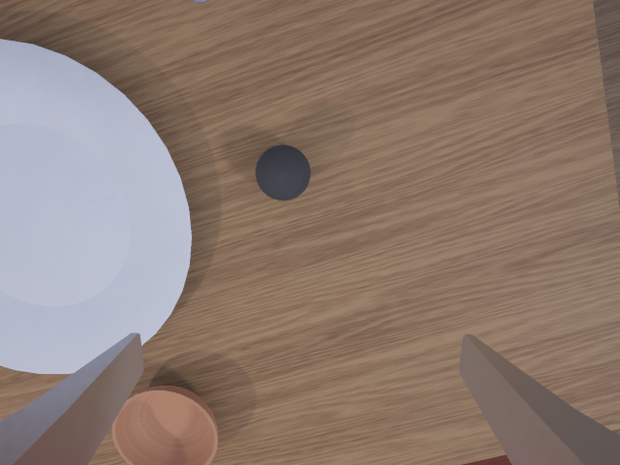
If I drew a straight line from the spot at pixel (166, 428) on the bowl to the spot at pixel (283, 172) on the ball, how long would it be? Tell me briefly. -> Roughly 27.2 cm in a straight line.
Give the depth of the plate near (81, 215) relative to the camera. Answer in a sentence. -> Its depth is about 31.1 cm.
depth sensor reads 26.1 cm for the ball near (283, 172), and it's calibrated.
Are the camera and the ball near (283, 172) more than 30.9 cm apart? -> No.
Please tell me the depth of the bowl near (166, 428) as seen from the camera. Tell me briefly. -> 35.9 cm.
